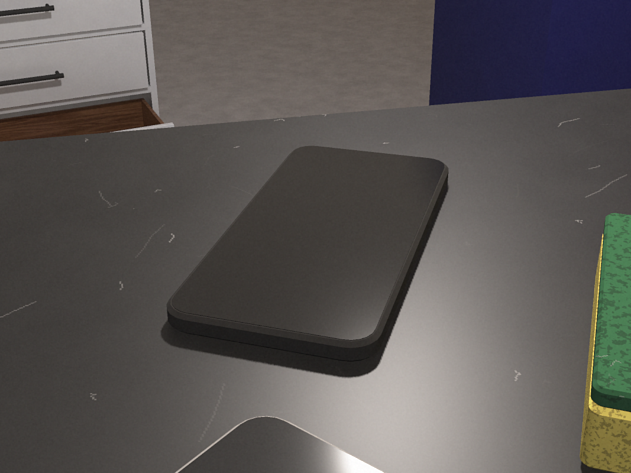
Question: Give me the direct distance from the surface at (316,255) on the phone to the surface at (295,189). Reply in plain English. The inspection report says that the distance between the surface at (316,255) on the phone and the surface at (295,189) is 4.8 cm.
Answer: I'll go with the given 4.8 cm.

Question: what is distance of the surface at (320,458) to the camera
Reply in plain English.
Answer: It's 19.3 cm away.

